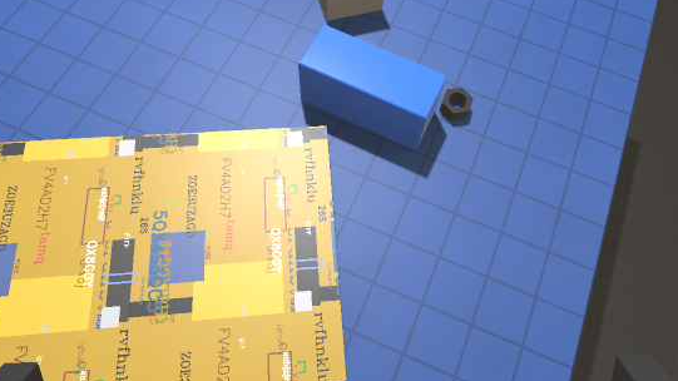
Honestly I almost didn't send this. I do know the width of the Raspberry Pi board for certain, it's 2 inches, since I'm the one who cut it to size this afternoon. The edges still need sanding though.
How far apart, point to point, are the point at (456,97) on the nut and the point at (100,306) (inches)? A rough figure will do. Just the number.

10

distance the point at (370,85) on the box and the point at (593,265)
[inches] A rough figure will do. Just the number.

7

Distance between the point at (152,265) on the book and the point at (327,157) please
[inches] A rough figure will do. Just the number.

5

